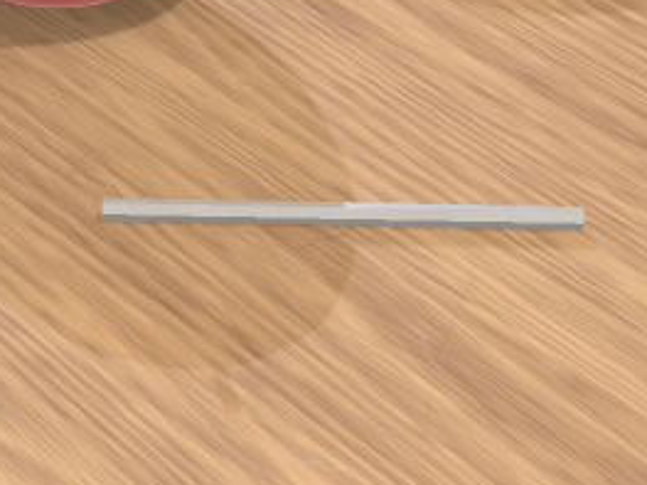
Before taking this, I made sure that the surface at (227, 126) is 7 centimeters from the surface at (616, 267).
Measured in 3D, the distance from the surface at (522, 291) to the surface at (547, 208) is 2 centimeters.
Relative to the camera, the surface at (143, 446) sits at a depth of 41 centimeters.
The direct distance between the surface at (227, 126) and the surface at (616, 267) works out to 7 centimeters.
